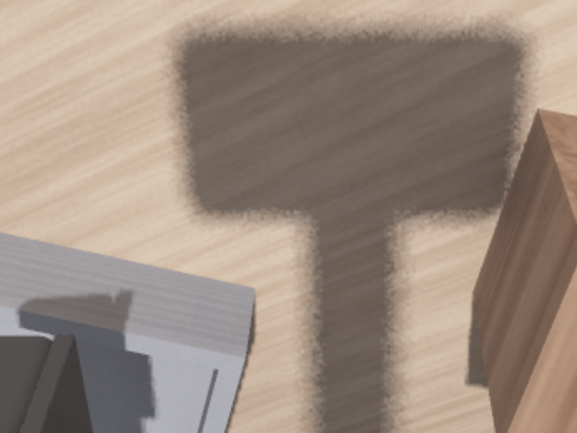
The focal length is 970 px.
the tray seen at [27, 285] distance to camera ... 5.9 inches
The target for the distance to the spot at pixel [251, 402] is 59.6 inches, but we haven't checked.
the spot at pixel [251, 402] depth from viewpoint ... 7 inches
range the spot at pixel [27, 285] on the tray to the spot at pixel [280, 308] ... 1.6 inches
